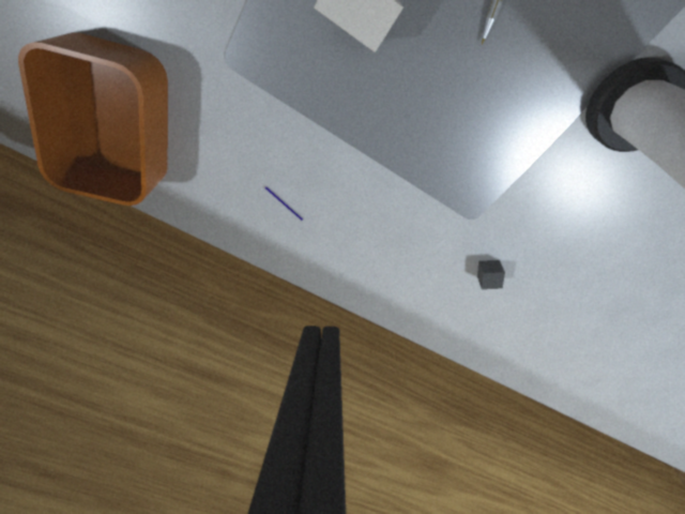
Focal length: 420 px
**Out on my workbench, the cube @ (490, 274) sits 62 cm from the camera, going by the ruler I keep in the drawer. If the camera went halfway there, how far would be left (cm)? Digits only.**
31

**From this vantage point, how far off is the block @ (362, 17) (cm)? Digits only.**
39.8

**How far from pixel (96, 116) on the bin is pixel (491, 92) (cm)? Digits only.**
49.4

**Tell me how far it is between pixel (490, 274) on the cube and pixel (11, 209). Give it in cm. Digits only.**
71.6

